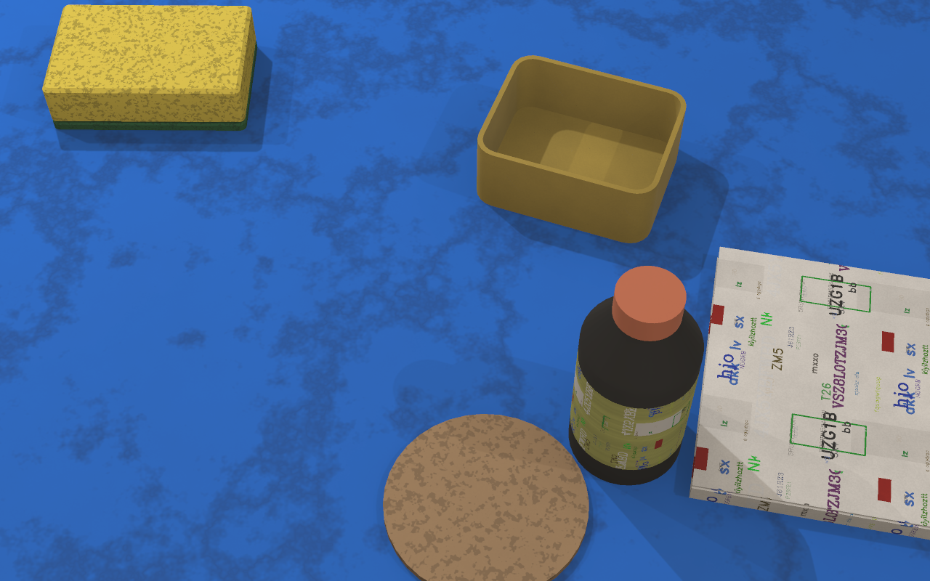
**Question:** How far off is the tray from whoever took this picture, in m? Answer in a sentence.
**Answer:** It's 0.789 meters away.

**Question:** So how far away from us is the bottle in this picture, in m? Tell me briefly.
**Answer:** 0.596 meters.

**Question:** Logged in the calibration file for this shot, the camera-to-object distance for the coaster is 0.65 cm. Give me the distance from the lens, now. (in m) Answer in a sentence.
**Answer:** 0.65 cm can't be right. It looks like about 0.652 meters.

